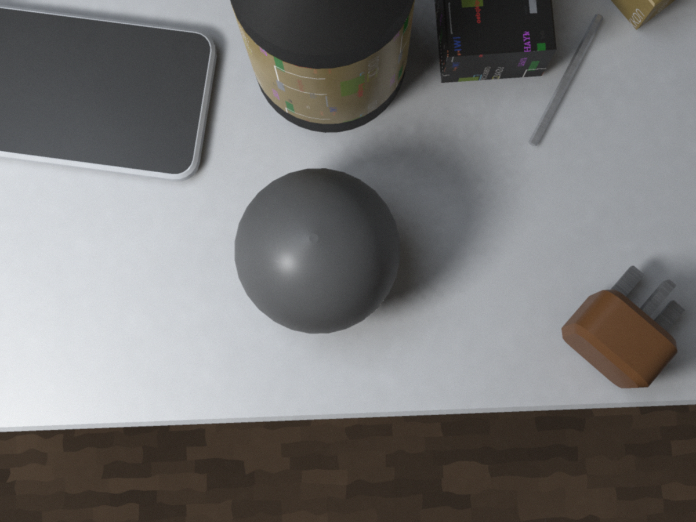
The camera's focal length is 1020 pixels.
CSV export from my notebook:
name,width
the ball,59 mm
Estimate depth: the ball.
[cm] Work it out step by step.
True size = 5.9 cm (as stated)
Endpoints: (234, 250), (399, 250)
Apparent size = 399 - 234 = 165 px
Depth = focal length · true size / apparent size = 1020 · 5.9 / 165 = 36.5 cm
